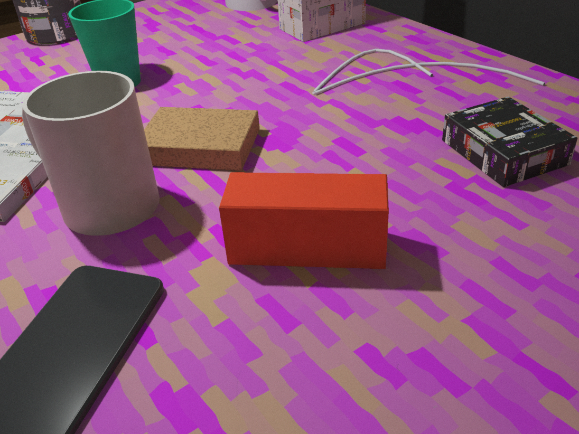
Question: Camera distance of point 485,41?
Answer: approx. 0.886 m

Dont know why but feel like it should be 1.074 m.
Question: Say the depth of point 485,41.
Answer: approx. 0.886 m

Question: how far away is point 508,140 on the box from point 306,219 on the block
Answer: approx. 0.211 m

